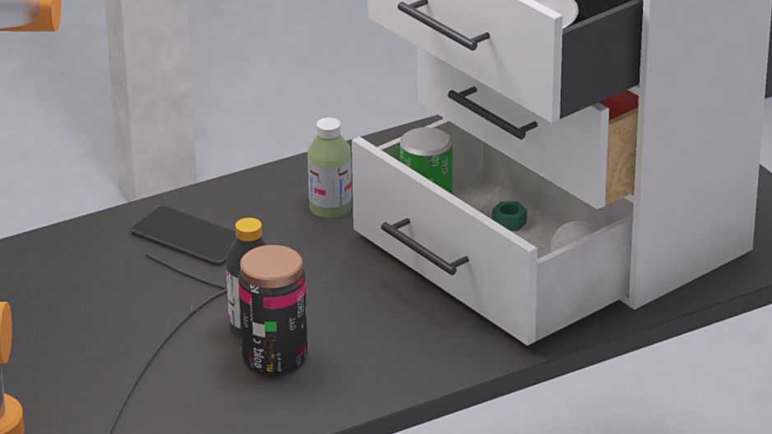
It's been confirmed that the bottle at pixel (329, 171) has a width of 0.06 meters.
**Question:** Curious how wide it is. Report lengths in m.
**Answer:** 0.06

